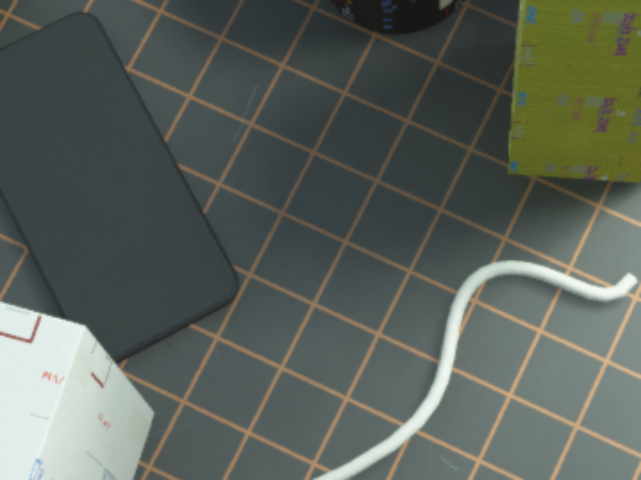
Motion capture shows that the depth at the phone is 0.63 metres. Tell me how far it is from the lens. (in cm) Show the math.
Distance: about 63.0 cm (given)
Answer: 63.0 cm
